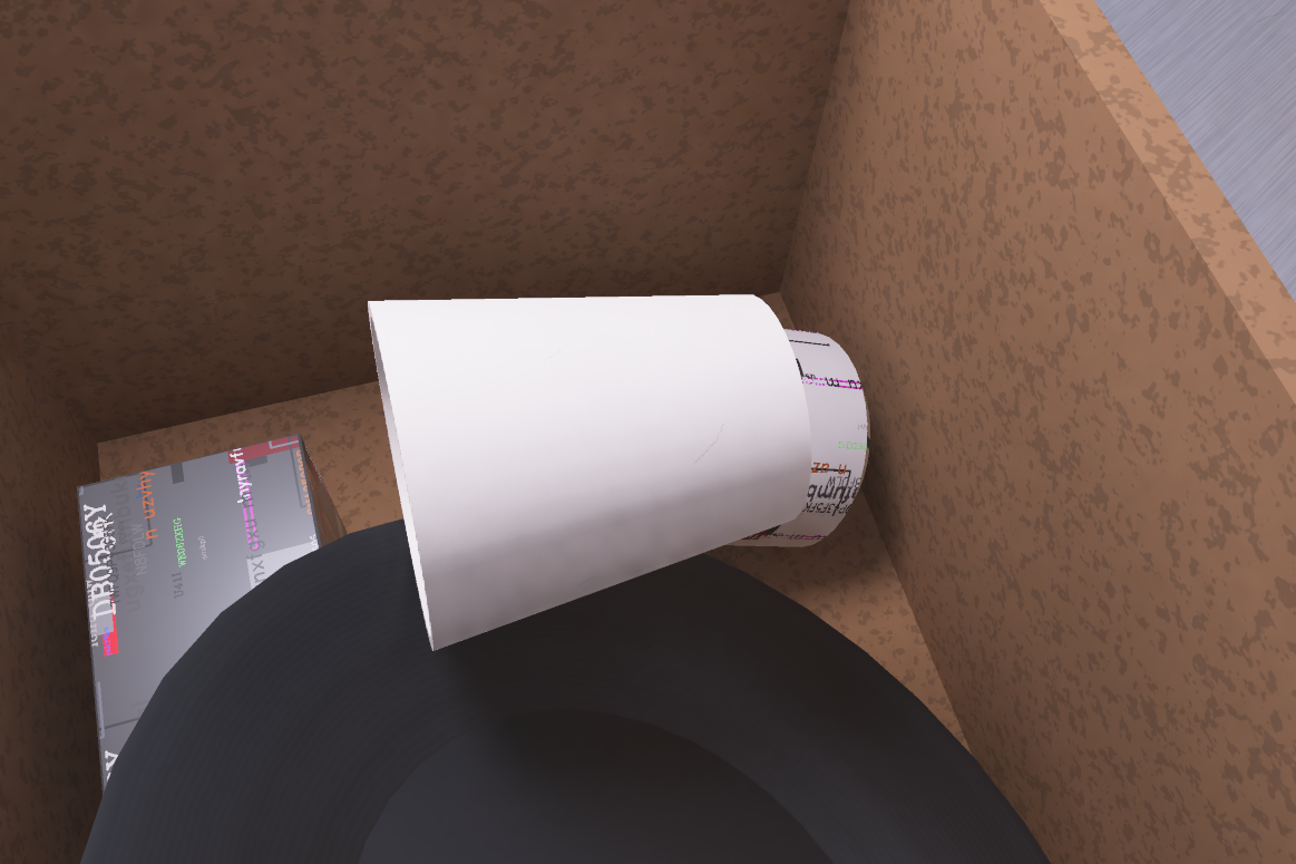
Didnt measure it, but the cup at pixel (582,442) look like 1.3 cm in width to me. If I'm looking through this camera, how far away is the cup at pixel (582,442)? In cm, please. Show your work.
True size ~ 5.8 cm
Opposite edges: (575, 297), (626, 579)
Size in the image = sqrt((626 - 575)**2 + (579 - 297)**2) = 287 px
Focal length ~ 1150 px
Distance from the camera = focal length * true size / size in the image = 1150 * 5.8 / 287 = 23.2 cm
